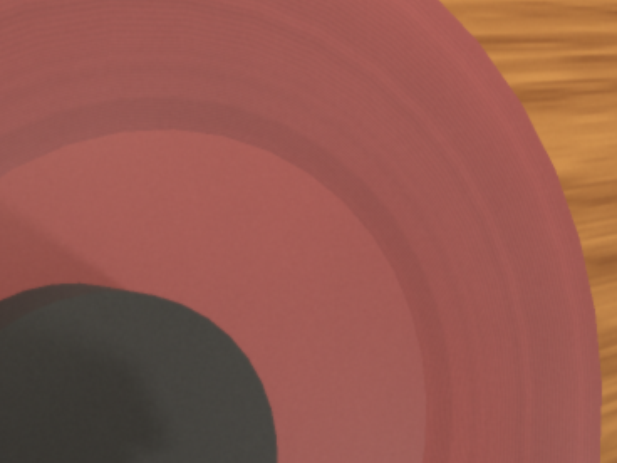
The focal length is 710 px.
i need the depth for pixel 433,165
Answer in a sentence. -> The depth is 153 mm.
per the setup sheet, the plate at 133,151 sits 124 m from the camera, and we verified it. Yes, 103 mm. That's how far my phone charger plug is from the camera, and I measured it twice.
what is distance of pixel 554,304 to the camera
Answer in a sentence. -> Pixel 554,304 sits about 167 mm away.
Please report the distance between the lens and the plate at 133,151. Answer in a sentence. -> It looks closer to 124 mm, so I'd double-check that 124 m.
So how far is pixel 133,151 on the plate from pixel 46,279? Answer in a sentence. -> It's about 27 mm.
